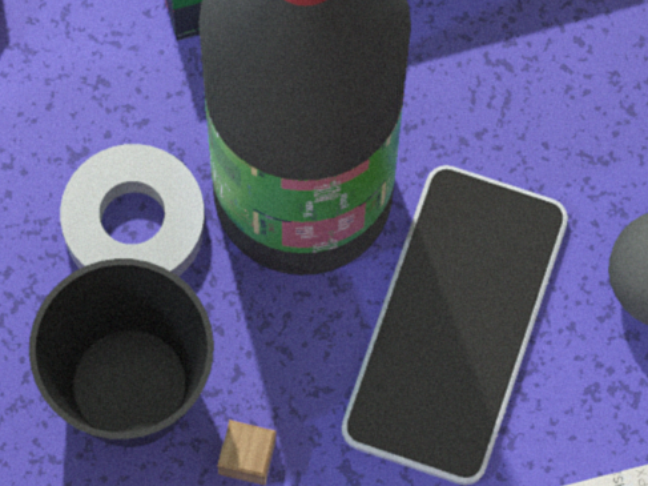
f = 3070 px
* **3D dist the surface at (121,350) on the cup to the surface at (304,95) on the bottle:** 0.26 m
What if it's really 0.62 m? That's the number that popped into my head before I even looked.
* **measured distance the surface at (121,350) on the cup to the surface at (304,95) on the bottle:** 0.26 m
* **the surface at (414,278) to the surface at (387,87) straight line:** 0.23 m
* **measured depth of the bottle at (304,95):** 1.25 m
